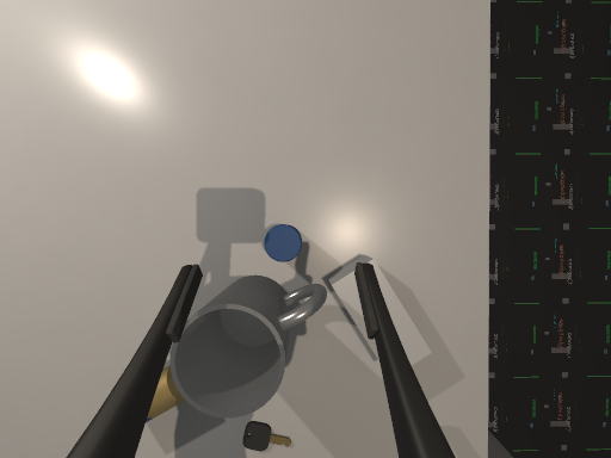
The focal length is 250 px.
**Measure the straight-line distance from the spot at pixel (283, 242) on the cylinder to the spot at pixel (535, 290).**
1.455 m

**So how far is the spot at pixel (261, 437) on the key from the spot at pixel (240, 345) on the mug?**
0.092 m

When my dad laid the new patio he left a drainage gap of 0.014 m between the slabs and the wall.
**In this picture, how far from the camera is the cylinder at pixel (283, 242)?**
0.207 m

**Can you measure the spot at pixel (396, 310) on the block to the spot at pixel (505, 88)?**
1.43 m

